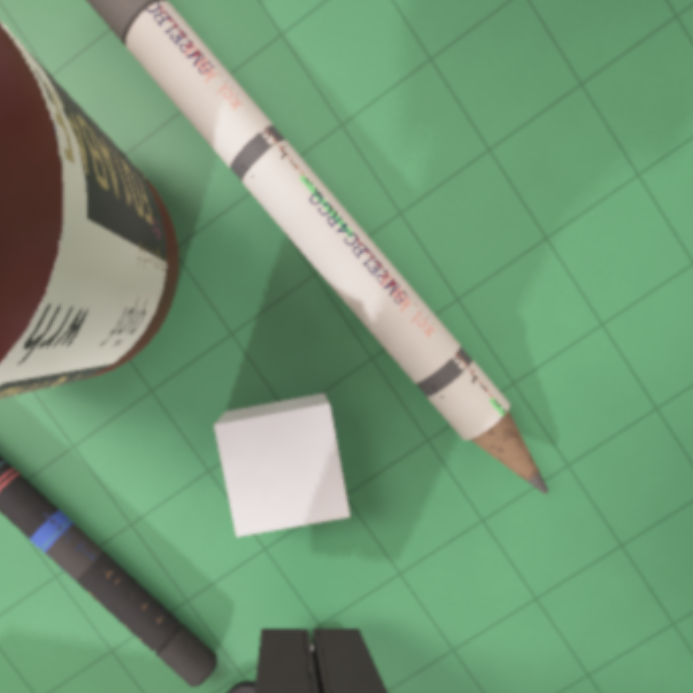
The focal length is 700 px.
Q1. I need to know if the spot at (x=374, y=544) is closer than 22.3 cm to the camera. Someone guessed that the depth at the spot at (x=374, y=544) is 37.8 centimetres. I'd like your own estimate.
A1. yes

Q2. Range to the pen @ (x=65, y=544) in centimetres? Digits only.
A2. 13.4

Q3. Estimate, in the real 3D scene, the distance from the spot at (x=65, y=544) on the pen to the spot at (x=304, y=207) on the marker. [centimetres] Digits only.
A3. 8.2

